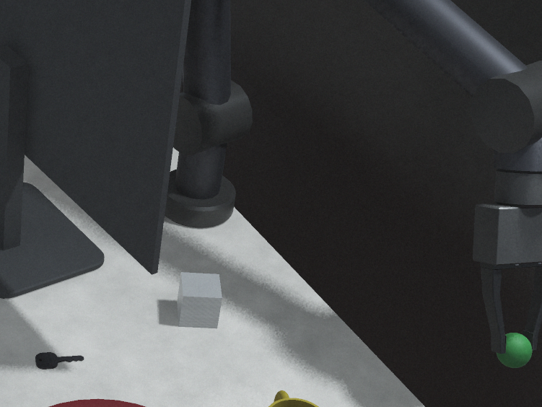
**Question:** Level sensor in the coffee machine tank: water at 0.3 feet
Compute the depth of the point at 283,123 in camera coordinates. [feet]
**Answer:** 6.7 feet

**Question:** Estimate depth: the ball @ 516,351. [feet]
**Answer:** 4.5 feet

